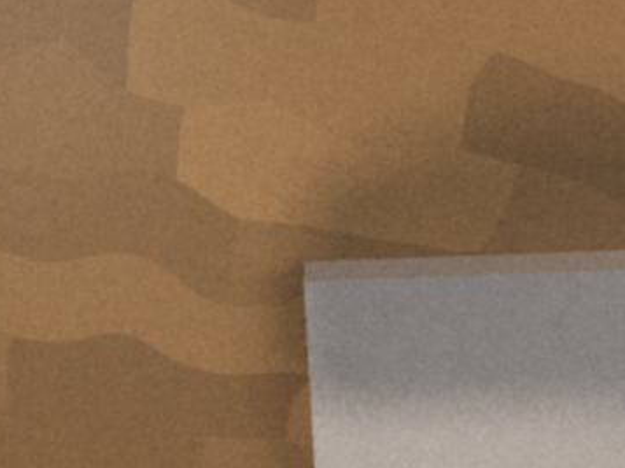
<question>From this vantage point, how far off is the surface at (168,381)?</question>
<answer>22 centimetres</answer>
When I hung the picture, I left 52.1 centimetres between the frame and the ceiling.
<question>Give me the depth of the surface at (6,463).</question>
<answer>22.9 centimetres</answer>
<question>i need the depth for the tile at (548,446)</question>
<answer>21.5 centimetres</answer>
